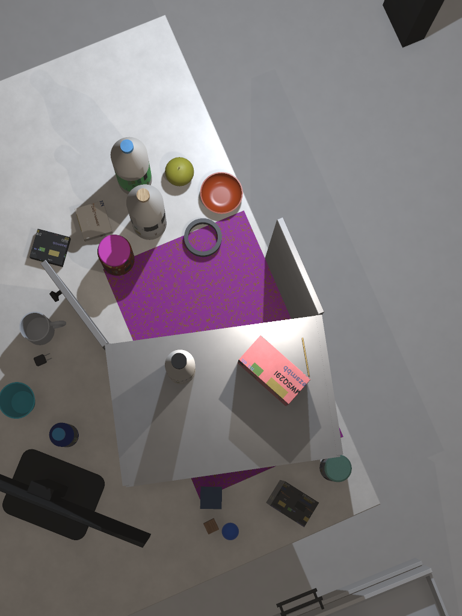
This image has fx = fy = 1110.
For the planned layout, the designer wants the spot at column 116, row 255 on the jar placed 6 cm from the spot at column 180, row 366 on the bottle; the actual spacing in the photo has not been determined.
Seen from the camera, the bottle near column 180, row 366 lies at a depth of 210 cm.
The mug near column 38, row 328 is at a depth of 280 cm.
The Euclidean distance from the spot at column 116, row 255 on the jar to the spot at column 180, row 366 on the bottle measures 67 cm.
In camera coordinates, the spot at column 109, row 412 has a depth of 278 cm.
